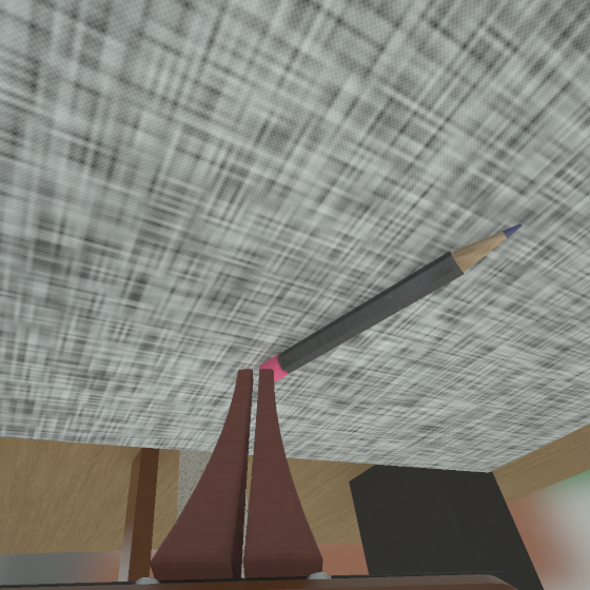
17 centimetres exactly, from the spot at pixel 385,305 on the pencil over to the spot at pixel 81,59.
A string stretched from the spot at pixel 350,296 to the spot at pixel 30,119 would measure 16.4 centimetres.
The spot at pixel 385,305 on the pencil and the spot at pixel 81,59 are 17 centimetres apart.
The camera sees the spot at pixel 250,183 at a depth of 17.2 centimetres.
